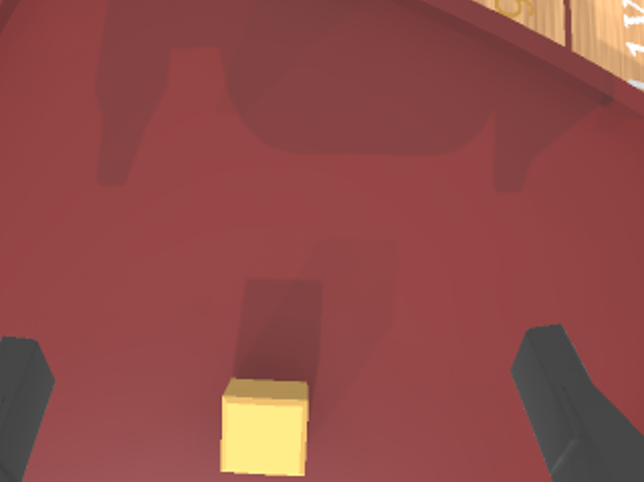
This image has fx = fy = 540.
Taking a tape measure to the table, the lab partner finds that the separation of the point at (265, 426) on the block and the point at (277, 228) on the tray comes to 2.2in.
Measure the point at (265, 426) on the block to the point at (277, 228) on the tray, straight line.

2.2in

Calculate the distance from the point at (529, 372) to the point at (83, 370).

4.9in

